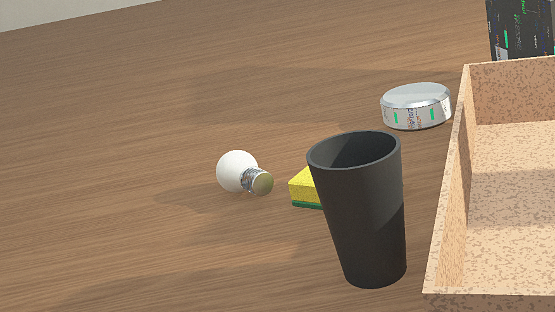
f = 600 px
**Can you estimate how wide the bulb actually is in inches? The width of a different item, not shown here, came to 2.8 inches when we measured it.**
About 1.6 inches

